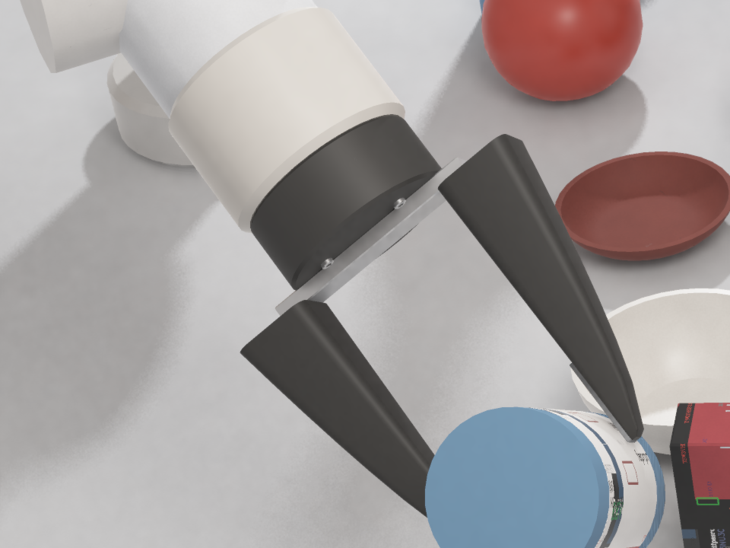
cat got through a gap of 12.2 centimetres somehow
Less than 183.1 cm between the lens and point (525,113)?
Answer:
yes
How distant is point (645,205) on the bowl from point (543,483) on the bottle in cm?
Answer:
~40.7 cm
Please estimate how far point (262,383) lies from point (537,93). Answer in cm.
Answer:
~23.1 cm
